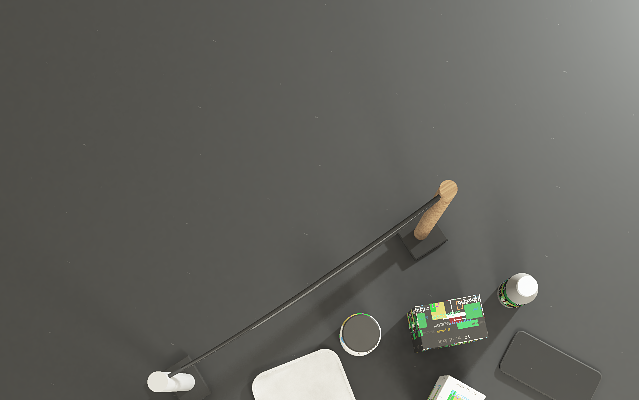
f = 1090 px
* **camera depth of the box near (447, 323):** 1.62 m
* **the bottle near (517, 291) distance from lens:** 1.66 m
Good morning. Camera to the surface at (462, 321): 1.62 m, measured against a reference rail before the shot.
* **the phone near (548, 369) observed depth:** 1.76 m
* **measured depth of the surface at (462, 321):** 1.62 m
